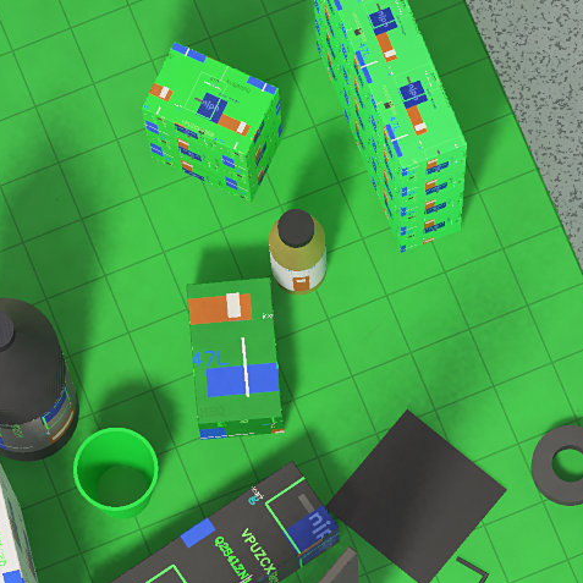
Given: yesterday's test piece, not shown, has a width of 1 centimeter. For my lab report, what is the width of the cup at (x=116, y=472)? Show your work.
Distance ≈ 345.8 cm
Edges: (86, 440), (149, 502)
Span in pixels = √((149 - 86)² + (502 - 440)²) = 88 px
Focal length ≈ 4200 px
Real span = distance × span in pixels / focal length = 345.8 × 88 / 4200 = 7.2 cm
